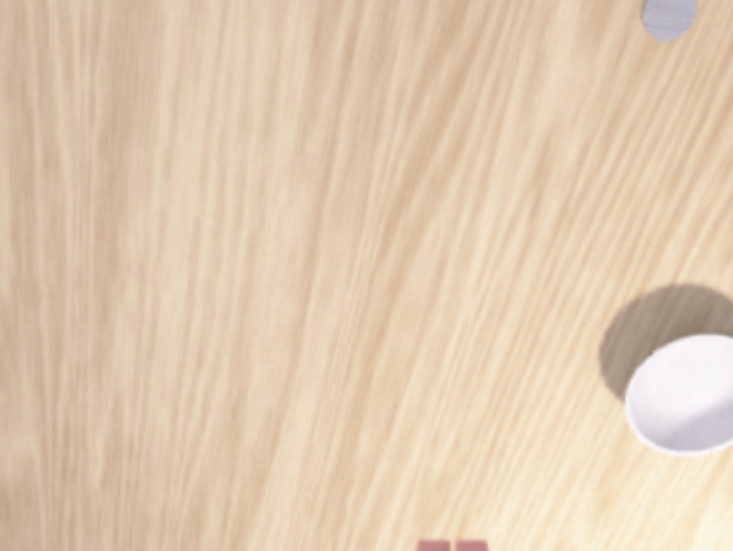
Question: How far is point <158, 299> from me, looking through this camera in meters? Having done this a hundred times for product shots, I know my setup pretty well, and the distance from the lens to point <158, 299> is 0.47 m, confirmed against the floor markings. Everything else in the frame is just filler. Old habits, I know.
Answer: 0.47 m

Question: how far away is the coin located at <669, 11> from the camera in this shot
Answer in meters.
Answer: 0.371 m

